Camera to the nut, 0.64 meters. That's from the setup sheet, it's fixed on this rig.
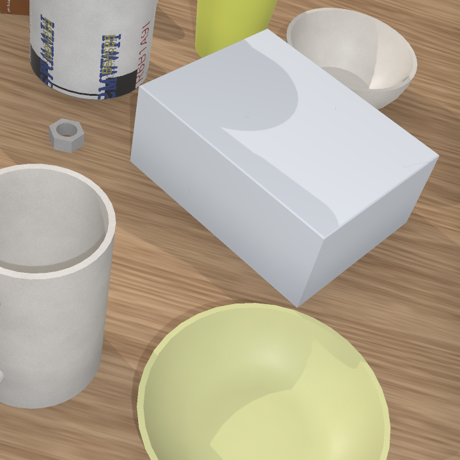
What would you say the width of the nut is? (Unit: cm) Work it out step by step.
Distance from the camera = 64.0 cm (as stated)
Edge pixels: (49, 132), (84, 139)
Size in the image = sqrt((84 - 49)**2 + (139 - 132)**2) = 36 px
Focal length ~ 820 px
True size = distance from the camera * size in the image / focal length = 64.0 * 36 / 820 = 2.8 cm
